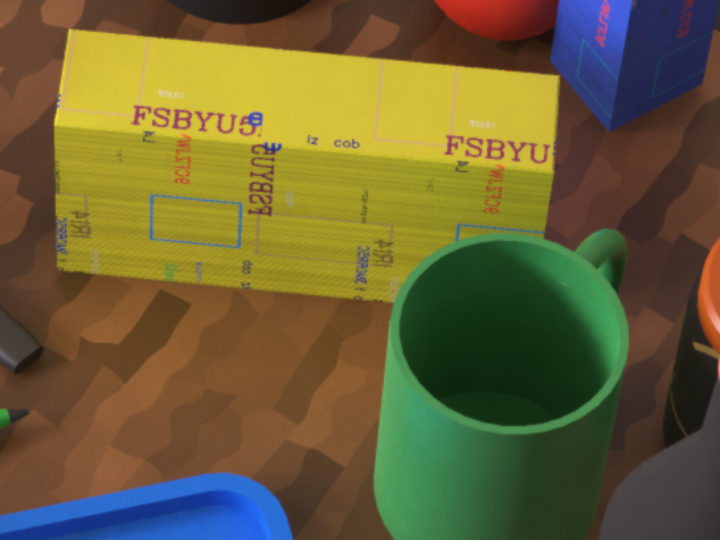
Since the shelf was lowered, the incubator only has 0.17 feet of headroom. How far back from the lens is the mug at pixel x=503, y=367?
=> 4.7 feet.
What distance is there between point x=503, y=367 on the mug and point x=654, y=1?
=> 0.5 feet.
